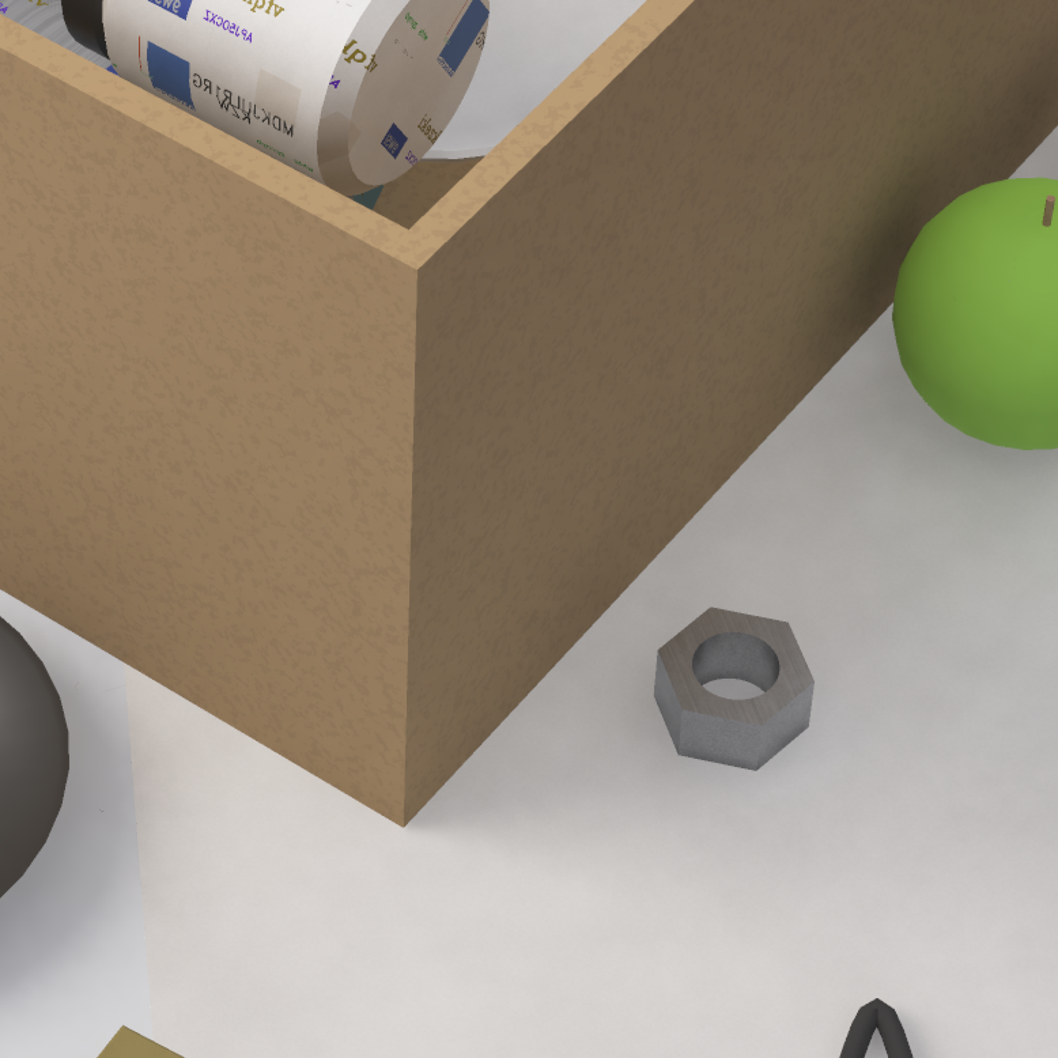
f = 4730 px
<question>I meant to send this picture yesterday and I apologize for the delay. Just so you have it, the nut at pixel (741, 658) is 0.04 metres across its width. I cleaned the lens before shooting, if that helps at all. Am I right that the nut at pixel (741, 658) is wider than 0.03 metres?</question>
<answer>yep</answer>
